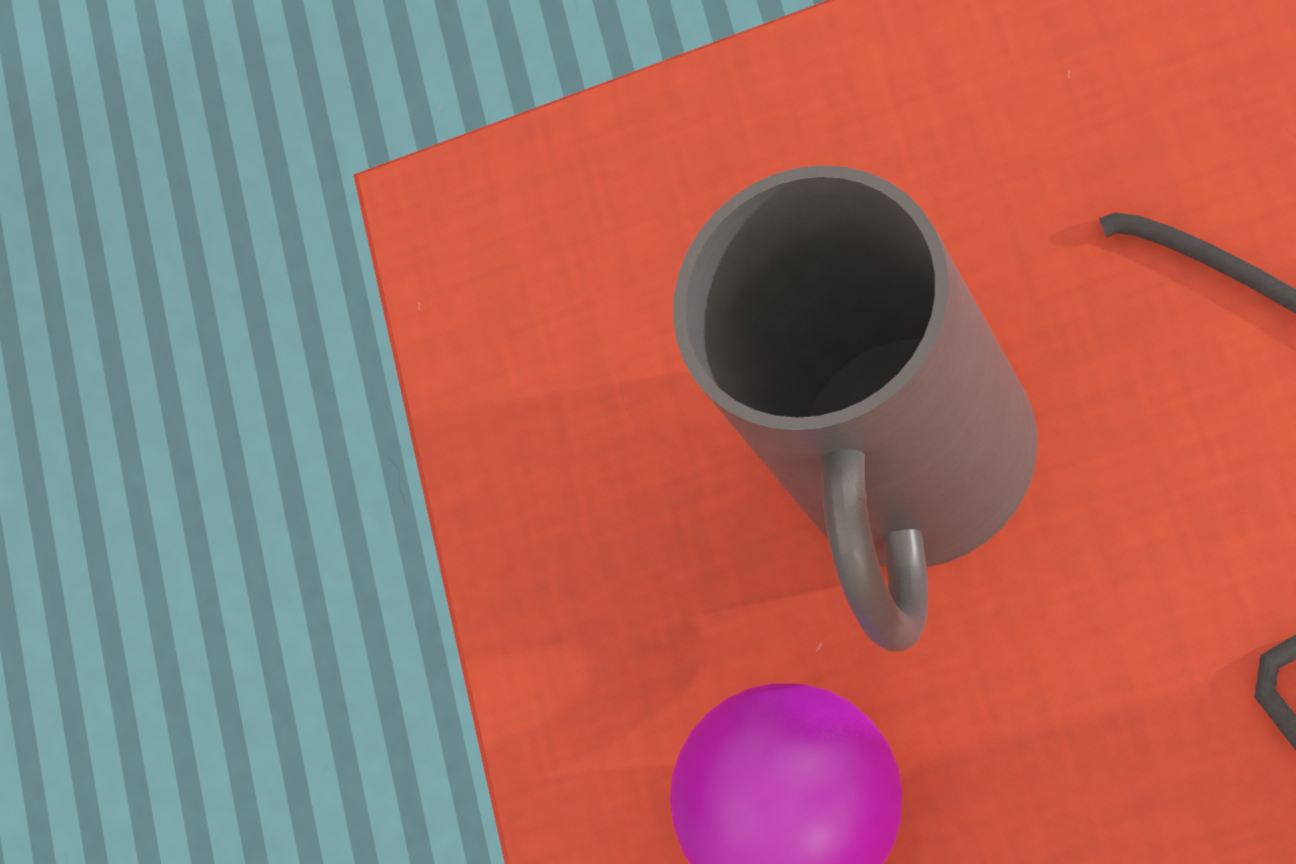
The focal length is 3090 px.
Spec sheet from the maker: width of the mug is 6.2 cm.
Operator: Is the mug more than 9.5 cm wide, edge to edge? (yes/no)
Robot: No
